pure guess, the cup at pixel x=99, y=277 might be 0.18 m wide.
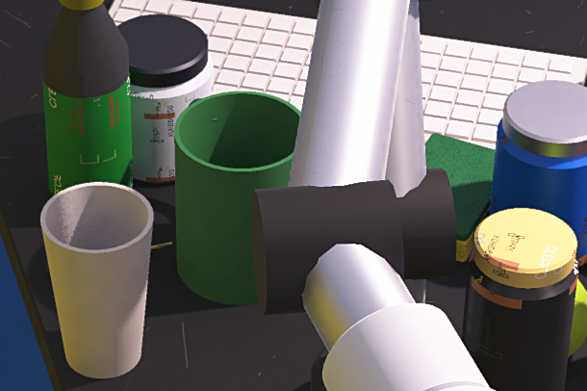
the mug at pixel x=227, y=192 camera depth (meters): 1.47
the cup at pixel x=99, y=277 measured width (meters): 0.06
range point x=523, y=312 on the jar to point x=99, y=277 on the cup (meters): 0.25
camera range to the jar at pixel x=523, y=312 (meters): 1.35
